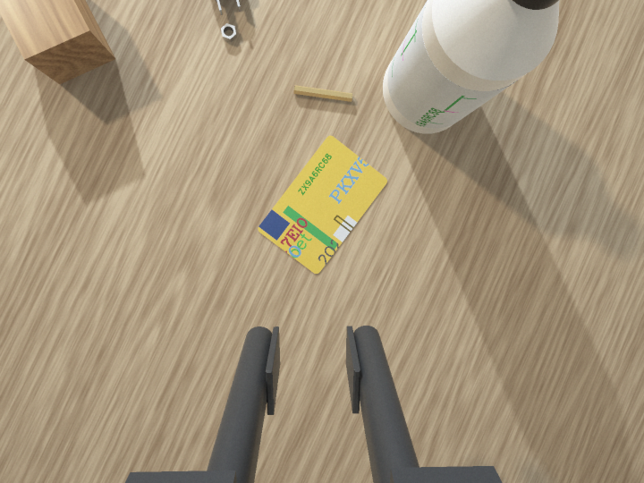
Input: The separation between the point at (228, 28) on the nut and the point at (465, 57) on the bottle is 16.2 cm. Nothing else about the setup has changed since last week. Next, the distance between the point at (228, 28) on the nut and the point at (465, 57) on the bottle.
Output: 16.2 cm.
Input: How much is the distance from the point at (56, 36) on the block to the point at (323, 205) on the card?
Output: 17.8 cm.
